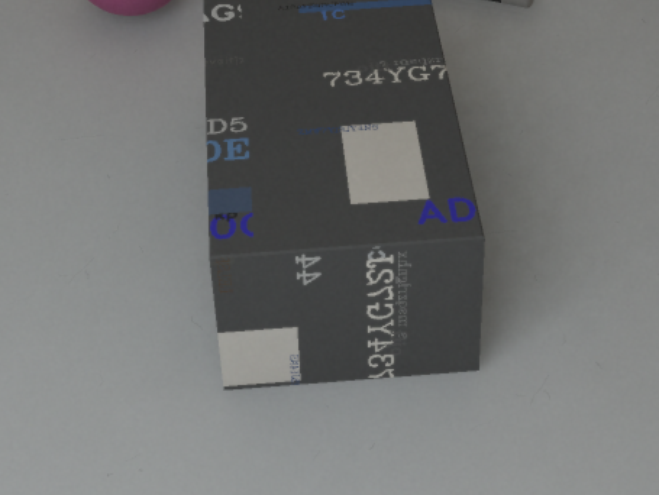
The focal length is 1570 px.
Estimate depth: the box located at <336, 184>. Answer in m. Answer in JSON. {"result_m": 0.542}
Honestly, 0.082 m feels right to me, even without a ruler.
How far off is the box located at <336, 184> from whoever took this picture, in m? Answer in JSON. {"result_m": 0.542}
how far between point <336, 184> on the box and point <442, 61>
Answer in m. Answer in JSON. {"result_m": 0.082}
